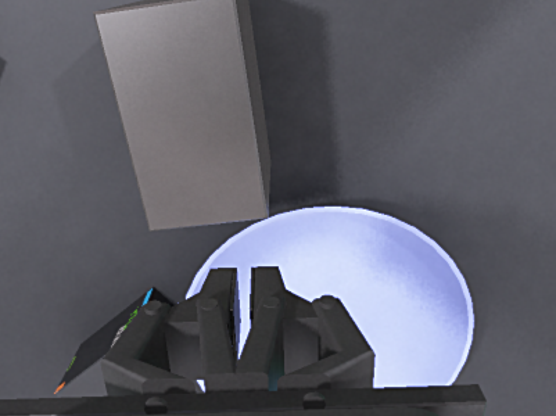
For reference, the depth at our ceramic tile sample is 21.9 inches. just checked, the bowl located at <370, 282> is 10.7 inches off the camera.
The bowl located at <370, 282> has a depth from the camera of 10.7 inches.
